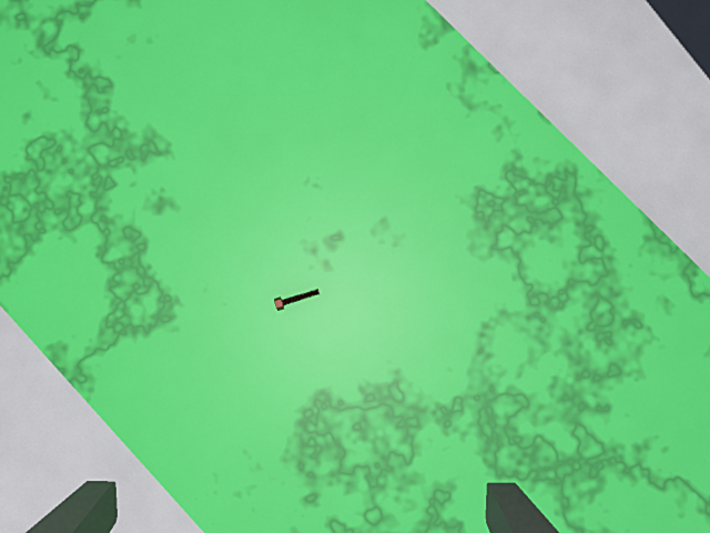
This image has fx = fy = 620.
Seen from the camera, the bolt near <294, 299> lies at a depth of 33.1 cm.
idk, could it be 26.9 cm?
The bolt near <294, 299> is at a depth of 33.1 cm.
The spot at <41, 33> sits 35 cm from the camera.
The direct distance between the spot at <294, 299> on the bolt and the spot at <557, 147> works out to 16.7 cm.
